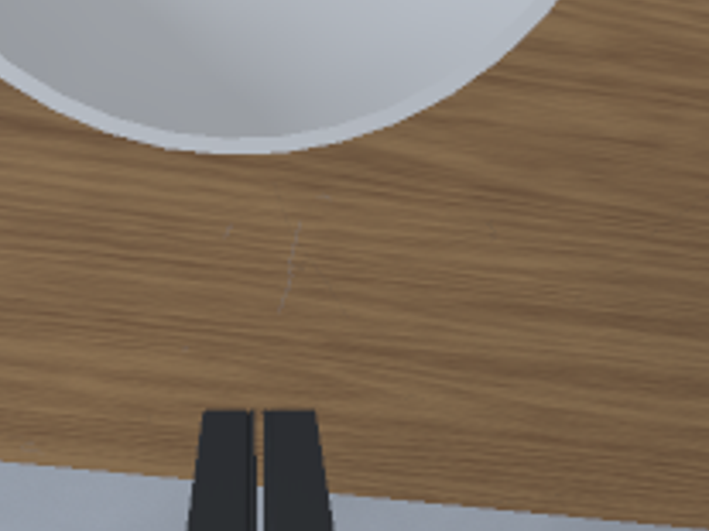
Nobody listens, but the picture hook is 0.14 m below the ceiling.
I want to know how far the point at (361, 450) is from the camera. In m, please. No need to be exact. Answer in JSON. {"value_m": 0.25}
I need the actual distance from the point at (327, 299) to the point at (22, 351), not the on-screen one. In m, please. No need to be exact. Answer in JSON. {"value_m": 0.06}
